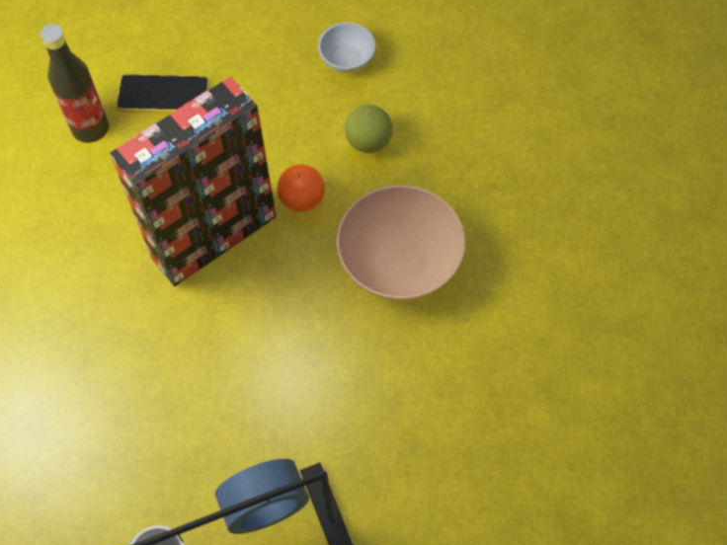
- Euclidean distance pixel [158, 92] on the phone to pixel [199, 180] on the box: 0.37 meters
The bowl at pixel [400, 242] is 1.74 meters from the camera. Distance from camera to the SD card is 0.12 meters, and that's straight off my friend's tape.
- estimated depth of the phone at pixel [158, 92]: 1.87 meters
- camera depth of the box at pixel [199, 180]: 1.54 meters
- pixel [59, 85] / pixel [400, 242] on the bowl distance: 0.55 meters
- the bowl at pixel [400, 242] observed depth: 1.74 meters
